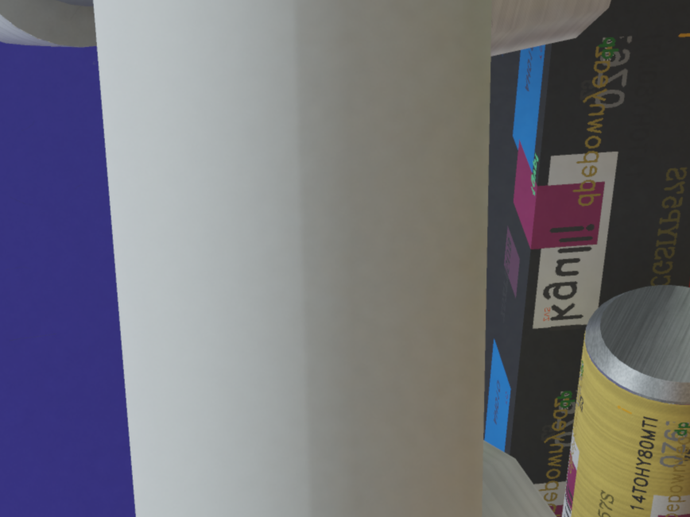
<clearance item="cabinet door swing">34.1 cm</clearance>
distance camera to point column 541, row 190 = 68.6 cm
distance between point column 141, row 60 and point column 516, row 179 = 32 cm
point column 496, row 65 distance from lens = 72.8 cm
